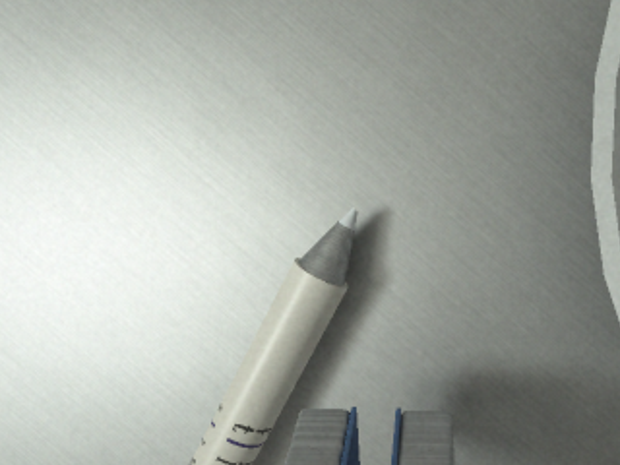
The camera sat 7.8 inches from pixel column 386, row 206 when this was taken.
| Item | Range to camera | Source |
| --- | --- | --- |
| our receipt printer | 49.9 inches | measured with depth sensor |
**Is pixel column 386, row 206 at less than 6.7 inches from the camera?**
no

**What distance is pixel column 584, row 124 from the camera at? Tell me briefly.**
7 inches.

